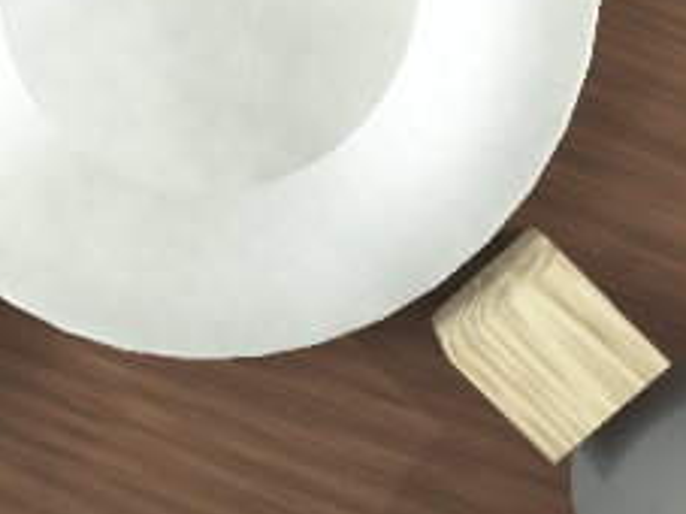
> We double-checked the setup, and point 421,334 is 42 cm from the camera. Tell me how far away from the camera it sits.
It's 42 cm away.
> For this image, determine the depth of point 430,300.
41.8 cm from the camera.
